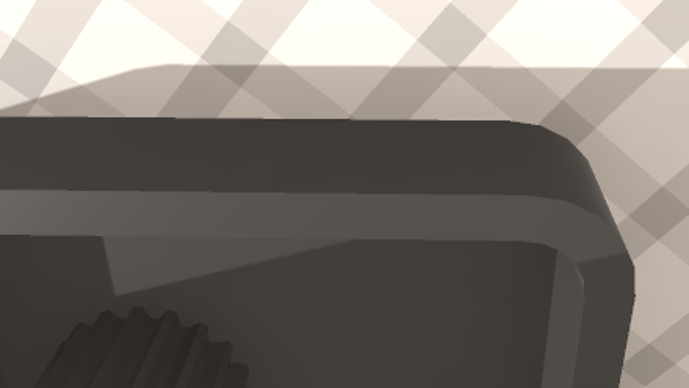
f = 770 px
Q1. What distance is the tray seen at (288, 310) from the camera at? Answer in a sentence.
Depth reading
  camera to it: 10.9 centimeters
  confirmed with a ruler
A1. The depth of the tray seen at (288, 310) is 10.9 centimeters.

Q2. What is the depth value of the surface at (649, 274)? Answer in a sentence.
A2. The distance from the camera to the surface at (649, 274) is 10.5 centimeters.

